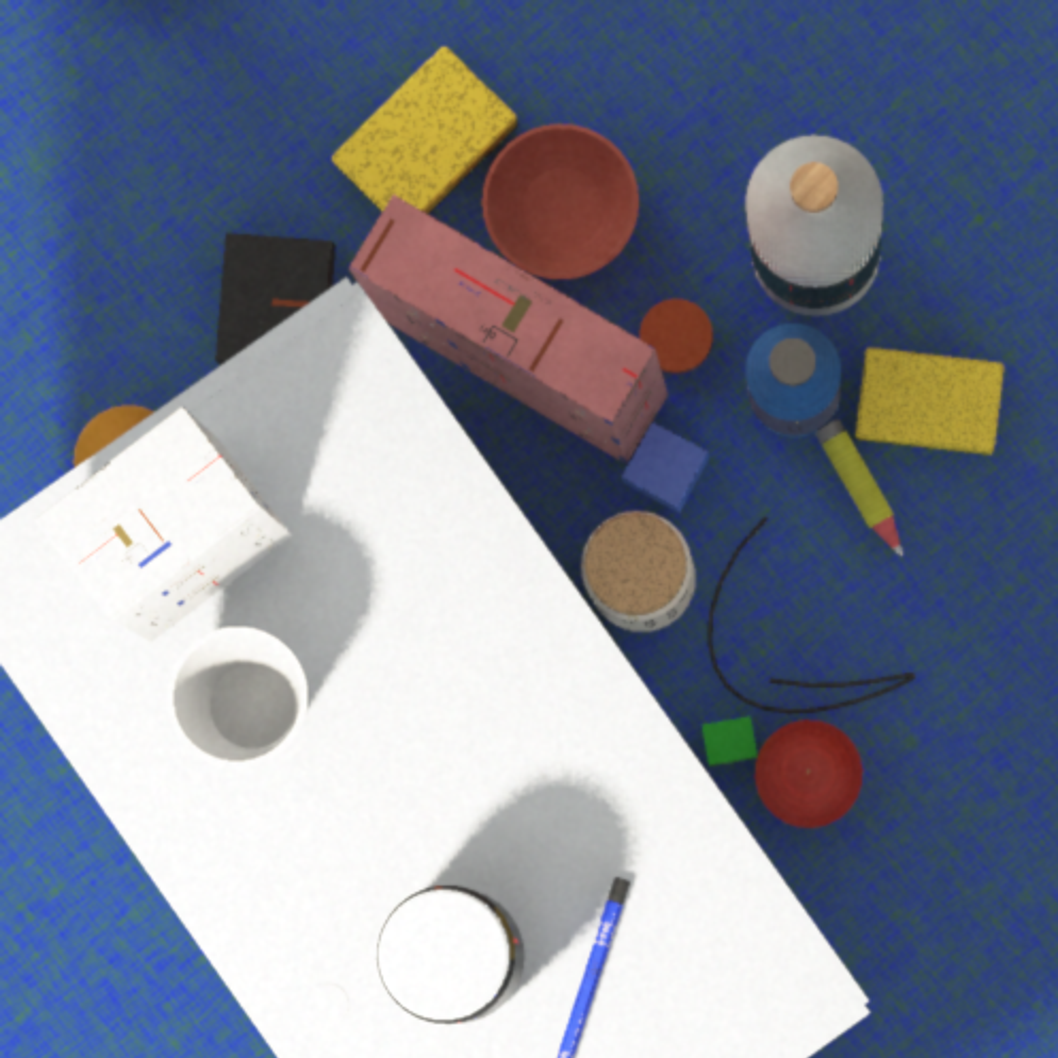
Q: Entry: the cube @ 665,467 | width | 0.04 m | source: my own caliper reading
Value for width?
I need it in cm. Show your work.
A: Actual size = 4.0 cm (given)
No estimate is needed, so the answer is 4.0 cm.
